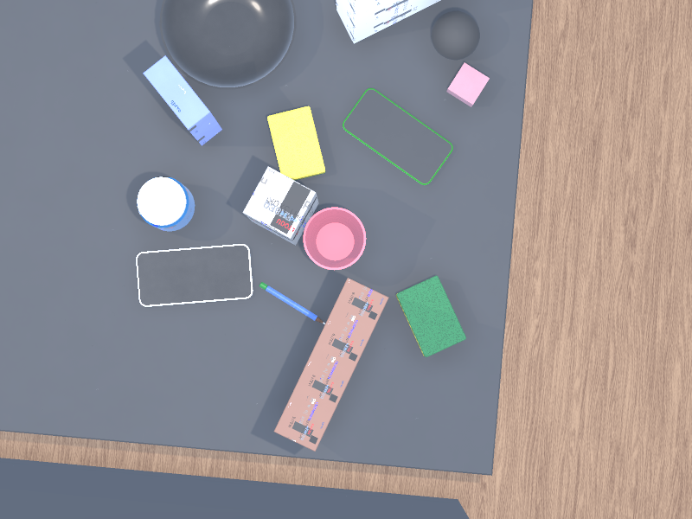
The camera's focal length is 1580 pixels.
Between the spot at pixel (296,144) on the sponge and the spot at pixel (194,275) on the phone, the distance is 0.8 feet.
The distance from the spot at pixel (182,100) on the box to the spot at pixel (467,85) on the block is 1.3 feet.
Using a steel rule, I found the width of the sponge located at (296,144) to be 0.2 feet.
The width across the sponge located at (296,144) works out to 0.2 feet.
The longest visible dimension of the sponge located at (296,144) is 0.3 feet.
